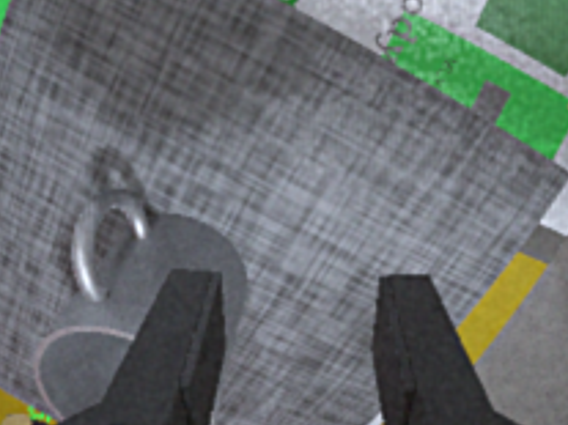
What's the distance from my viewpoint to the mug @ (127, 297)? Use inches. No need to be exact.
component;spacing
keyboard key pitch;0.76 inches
About 9 inches
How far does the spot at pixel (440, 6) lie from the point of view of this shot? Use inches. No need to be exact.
About 9 inches
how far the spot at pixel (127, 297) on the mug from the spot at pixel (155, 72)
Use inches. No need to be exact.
About 5 inches
